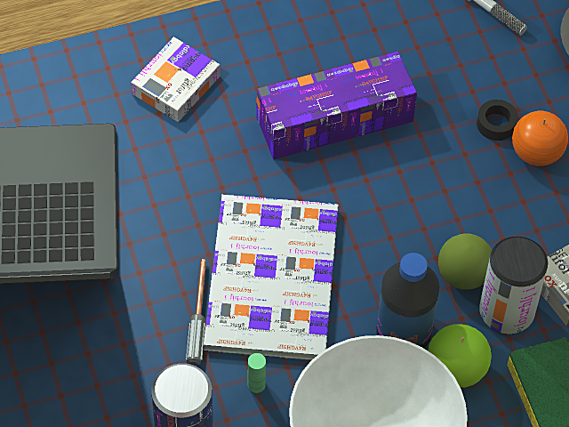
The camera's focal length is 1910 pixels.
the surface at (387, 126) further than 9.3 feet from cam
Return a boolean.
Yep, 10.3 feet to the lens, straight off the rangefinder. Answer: True
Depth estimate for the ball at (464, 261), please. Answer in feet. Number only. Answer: 9.6
